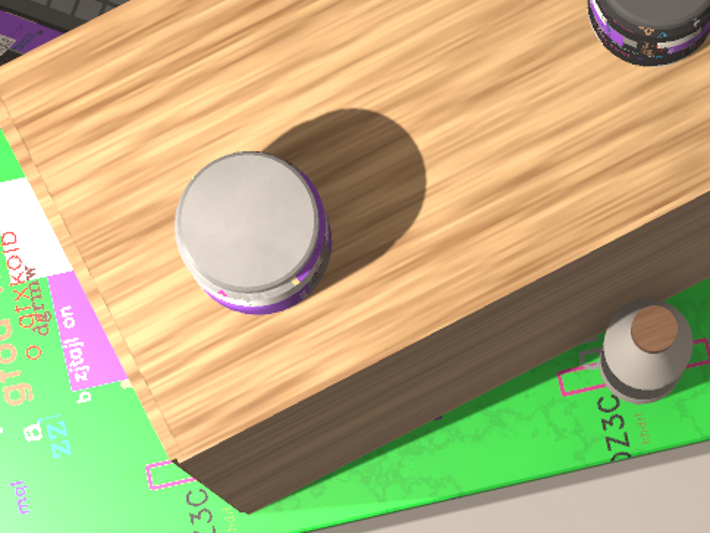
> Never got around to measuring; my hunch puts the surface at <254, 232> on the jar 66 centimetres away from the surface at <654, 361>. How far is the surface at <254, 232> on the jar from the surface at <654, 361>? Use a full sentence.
The Euclidean distance from the surface at <254, 232> on the jar to the surface at <654, 361> measures 52 centimetres.
